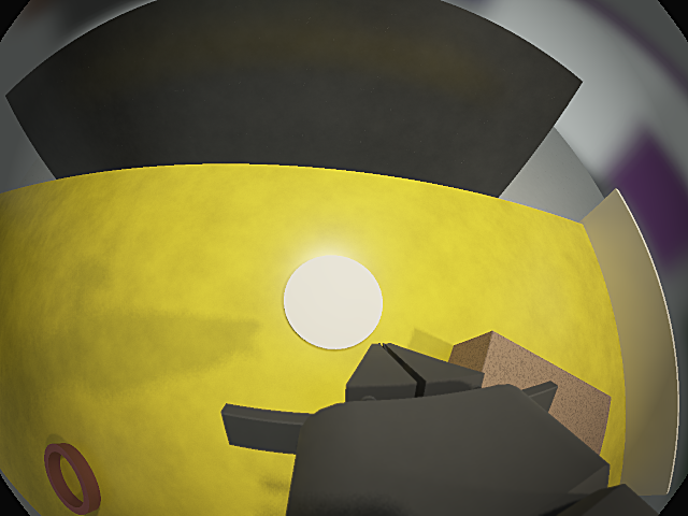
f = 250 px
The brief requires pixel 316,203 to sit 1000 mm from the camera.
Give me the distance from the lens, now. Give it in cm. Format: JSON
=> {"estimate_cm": 32.3}
